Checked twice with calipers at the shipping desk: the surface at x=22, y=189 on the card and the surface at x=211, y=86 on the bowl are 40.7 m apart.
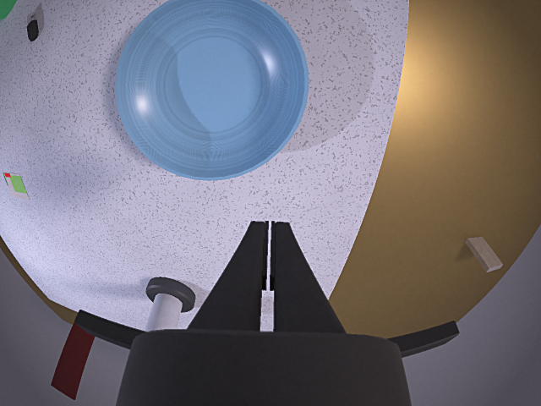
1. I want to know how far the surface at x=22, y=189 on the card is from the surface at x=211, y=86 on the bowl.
It looks closer to 40.7 cm, so I'd double-check that 40.7 m.
